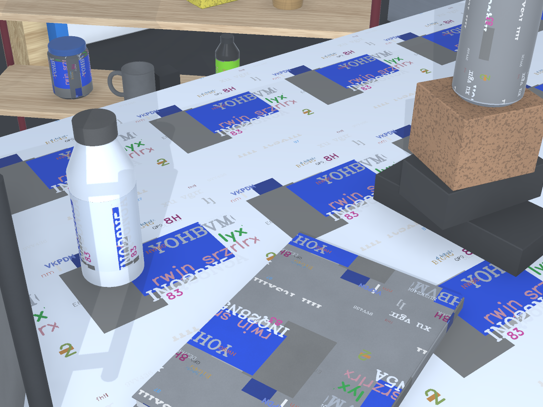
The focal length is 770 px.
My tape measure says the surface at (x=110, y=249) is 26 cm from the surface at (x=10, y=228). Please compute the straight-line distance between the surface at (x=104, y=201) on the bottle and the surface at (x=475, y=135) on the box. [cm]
around 27.5 centimeters

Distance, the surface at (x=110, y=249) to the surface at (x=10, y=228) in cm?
26 centimeters

